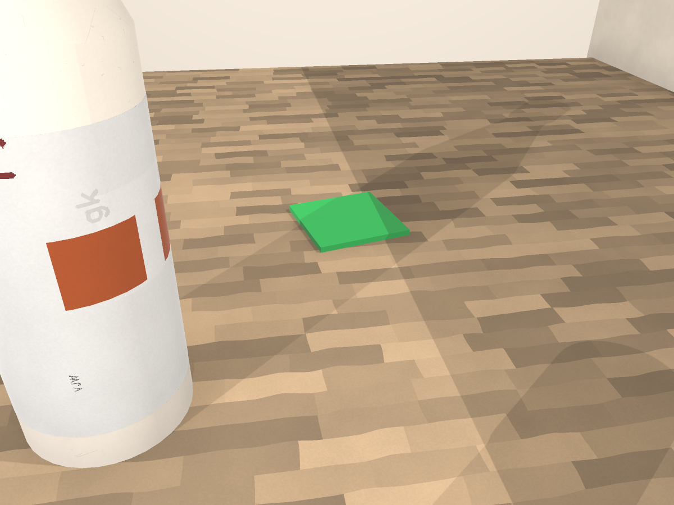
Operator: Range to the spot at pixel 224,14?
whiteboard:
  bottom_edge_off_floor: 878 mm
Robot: about 2188 mm
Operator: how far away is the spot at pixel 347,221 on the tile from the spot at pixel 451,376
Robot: about 131 mm
